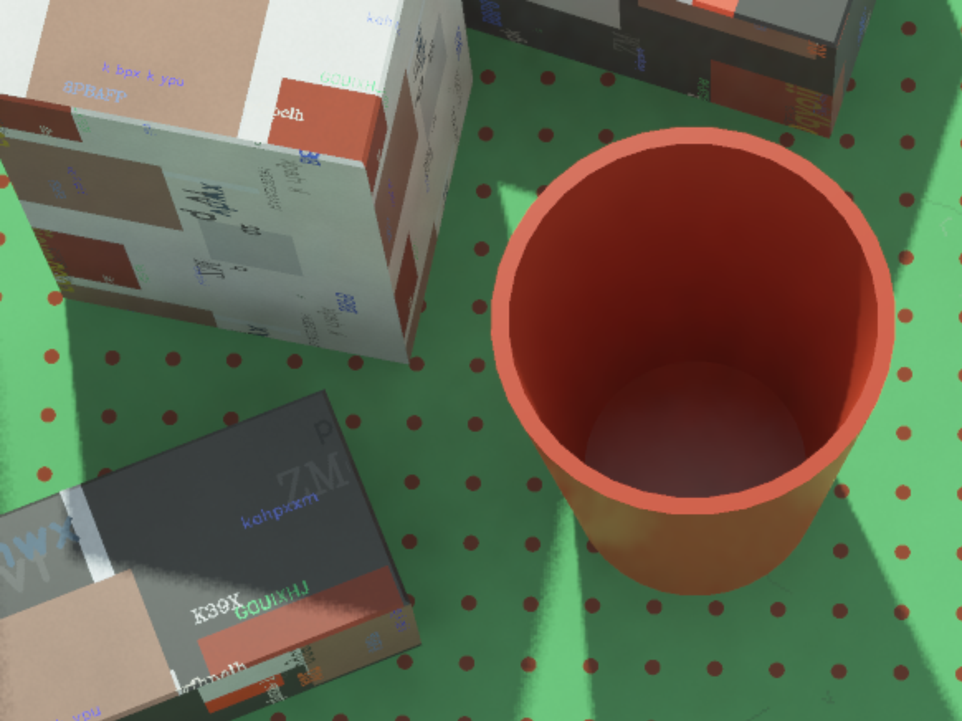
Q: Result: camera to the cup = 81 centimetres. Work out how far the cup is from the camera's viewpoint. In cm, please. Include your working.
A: Depth ≈ 81.0 cm (given)
So the depth is 81.0 cm.
